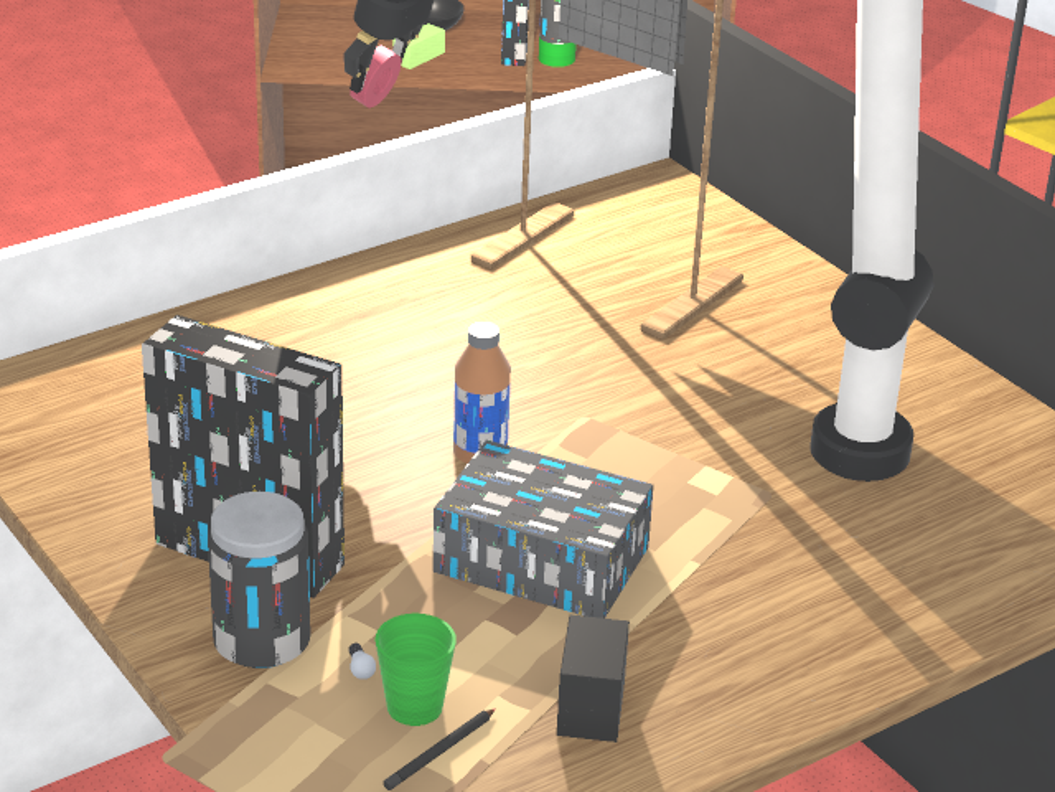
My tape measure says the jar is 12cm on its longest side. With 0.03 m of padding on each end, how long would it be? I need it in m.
0.18 m
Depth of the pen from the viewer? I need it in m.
1.47 m
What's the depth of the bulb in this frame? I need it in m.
1.52 m
